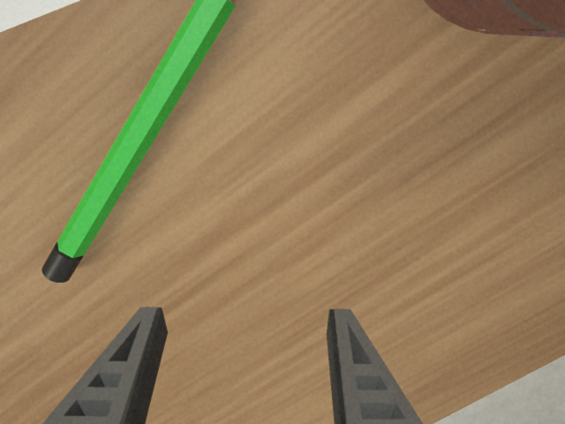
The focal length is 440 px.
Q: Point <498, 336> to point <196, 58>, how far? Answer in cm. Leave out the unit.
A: 16.6
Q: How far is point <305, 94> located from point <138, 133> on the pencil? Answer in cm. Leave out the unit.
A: 5.7
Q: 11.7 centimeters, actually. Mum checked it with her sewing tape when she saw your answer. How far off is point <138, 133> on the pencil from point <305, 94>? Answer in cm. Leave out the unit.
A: 11.7
